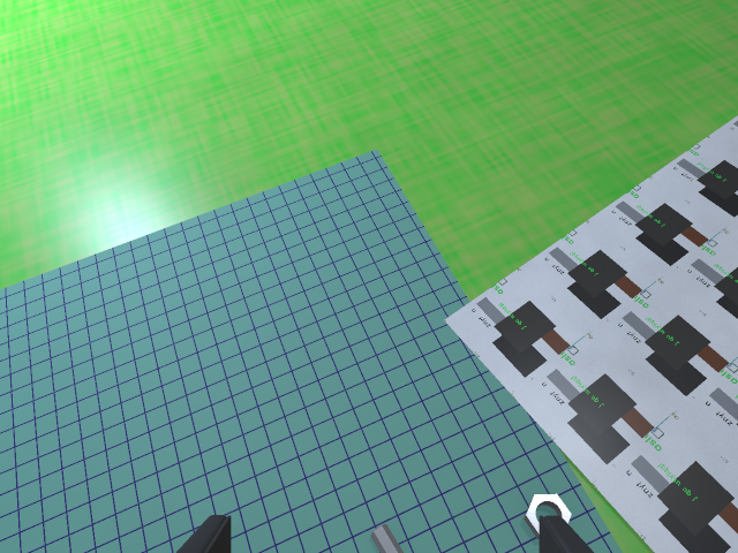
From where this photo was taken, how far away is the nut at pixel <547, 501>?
23.6 centimetres
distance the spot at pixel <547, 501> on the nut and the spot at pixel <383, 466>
7.2 centimetres
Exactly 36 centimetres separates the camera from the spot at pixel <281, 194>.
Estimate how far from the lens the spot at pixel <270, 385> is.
29 centimetres
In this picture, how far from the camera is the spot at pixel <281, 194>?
36 centimetres
